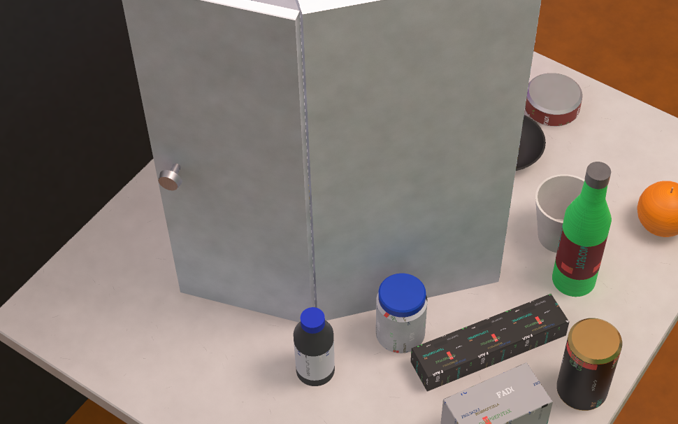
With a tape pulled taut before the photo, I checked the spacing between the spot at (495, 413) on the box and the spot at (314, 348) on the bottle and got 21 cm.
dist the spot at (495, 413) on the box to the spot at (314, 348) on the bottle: 21 cm.
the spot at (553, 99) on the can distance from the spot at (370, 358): 45 cm.
